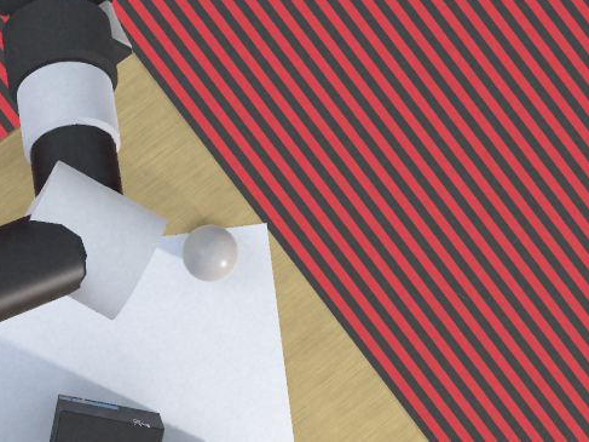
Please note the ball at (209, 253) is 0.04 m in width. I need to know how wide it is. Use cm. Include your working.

Actual size ≈ 4.0 cm, as given
So the width is 4.0 cm.
